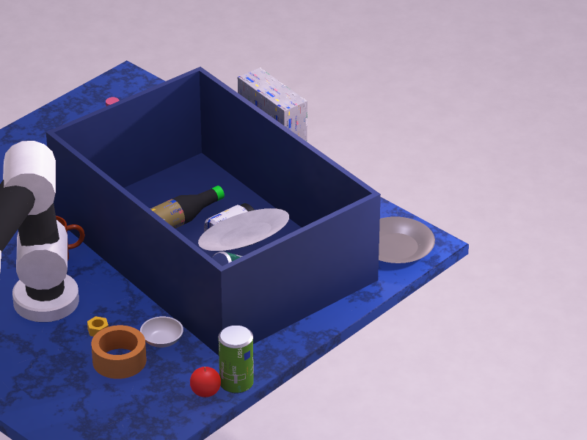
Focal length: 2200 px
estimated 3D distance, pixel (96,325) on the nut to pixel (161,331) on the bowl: 0.13 m
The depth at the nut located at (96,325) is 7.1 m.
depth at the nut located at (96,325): 7.1 m
